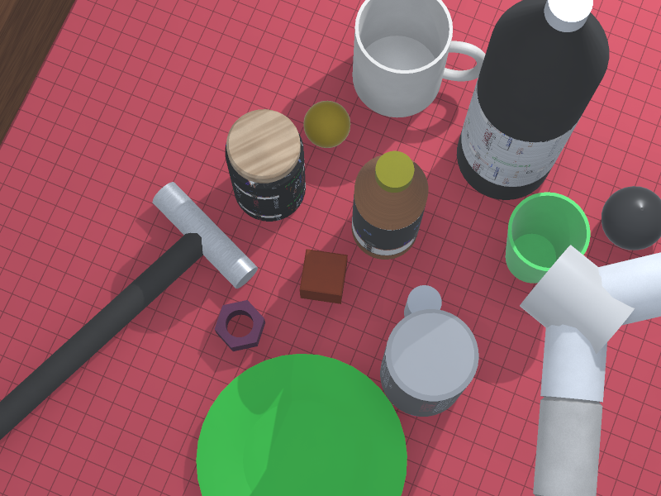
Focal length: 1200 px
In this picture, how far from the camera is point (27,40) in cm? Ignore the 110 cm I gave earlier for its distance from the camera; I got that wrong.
139.6 cm
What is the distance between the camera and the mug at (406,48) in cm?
112.9 cm
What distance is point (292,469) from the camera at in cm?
102.9 cm
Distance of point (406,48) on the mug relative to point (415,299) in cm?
25.5 cm
